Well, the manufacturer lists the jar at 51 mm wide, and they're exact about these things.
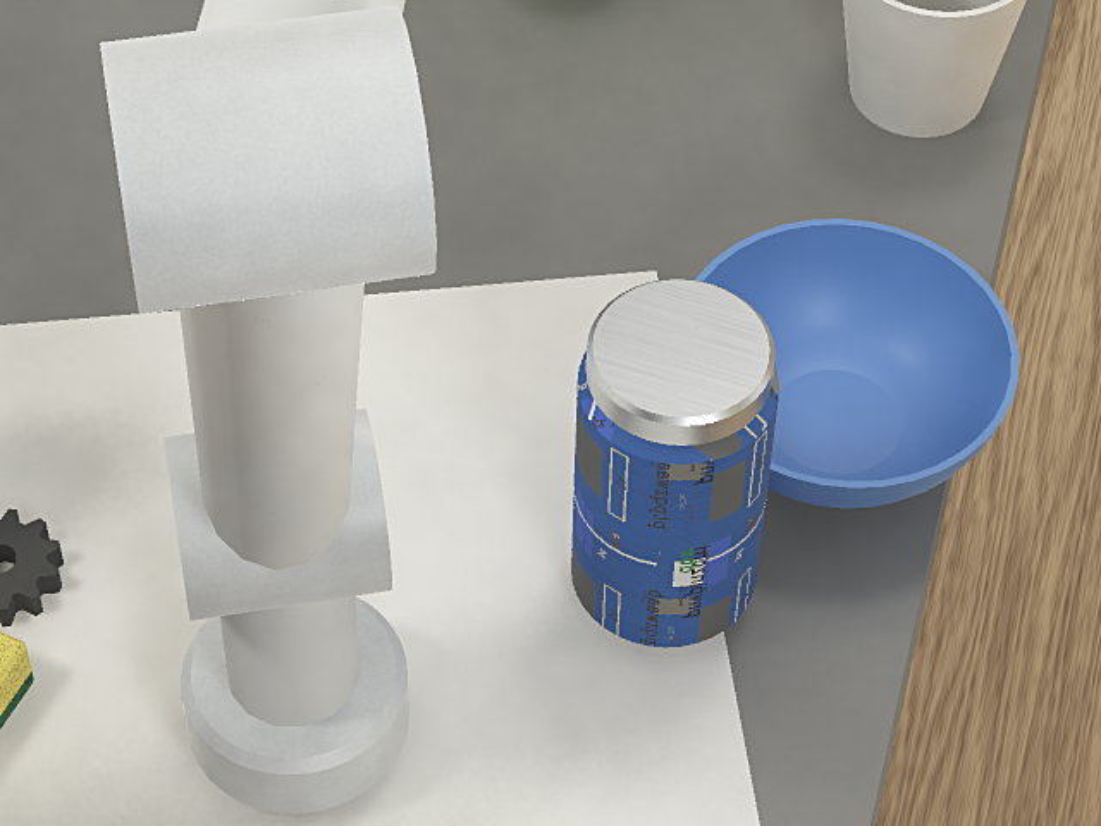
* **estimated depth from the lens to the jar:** 736 mm
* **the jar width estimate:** 51 mm
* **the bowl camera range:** 867 mm
